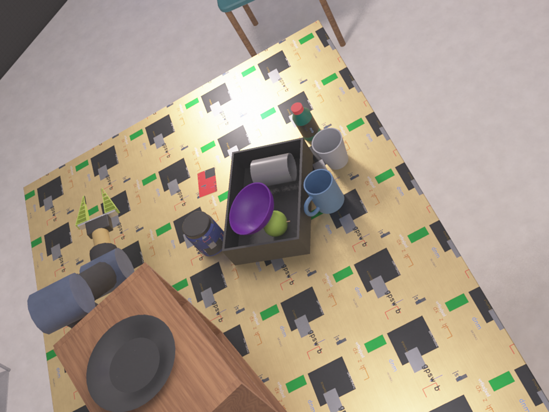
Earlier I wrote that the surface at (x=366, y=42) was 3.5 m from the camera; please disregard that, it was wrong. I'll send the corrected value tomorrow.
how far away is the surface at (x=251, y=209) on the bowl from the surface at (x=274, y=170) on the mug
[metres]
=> 0.11
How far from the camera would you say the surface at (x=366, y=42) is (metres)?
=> 3.42
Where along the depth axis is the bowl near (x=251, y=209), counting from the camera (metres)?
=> 1.9
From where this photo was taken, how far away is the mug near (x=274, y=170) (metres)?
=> 1.9
